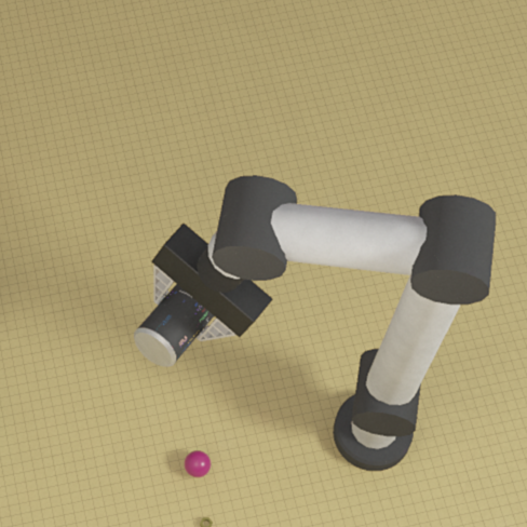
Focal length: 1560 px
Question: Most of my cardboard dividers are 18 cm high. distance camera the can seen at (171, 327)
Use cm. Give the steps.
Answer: Real size ≈ 9.6 cm
Edge pixels: (146, 356), (195, 300)
Apparent size = √((195 - 146)² + (356 - 300)²) = 74 px
Depth = focal length · real size / apparent size = 1560 · 9.6 / 74 = 202.4 cm
